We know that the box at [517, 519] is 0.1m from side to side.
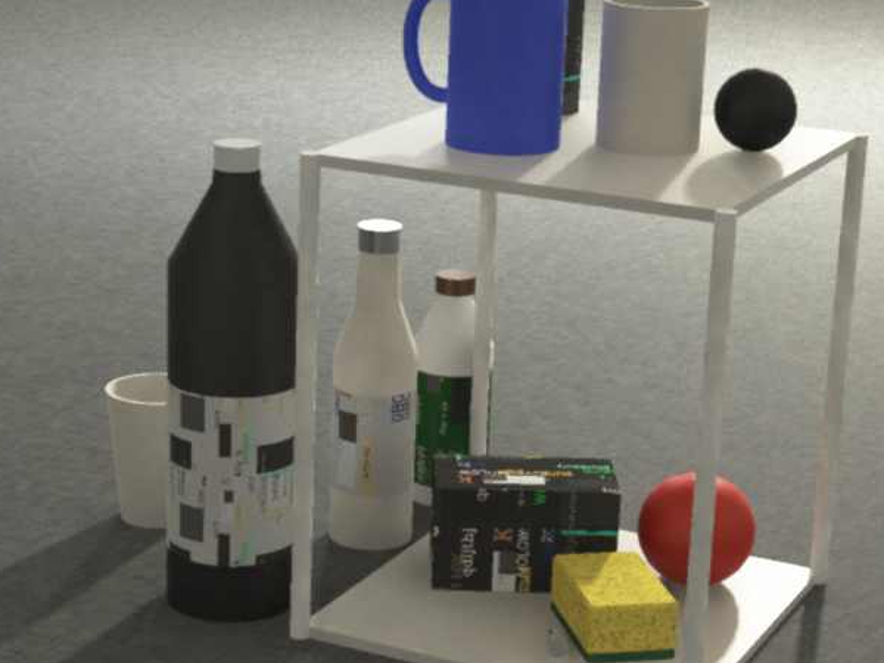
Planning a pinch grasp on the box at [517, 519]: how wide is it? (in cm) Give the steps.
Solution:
Physical size = 10.0 cm (your figure)
There's nothing to calculate: the width is 10.0 cm.
